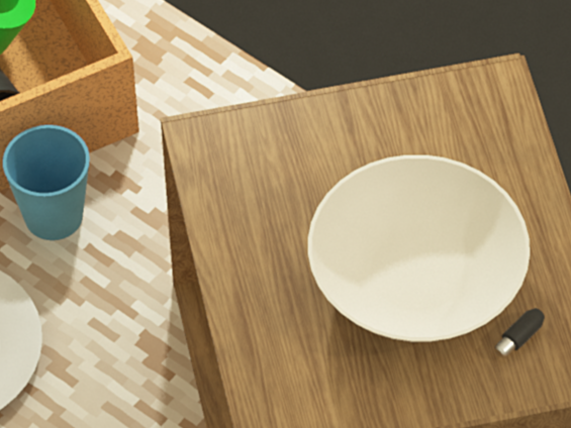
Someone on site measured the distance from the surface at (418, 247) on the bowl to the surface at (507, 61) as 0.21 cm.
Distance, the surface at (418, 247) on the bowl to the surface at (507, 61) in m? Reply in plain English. It looks closer to 0.21 meters, so I'd double-check that 0.21 cm.
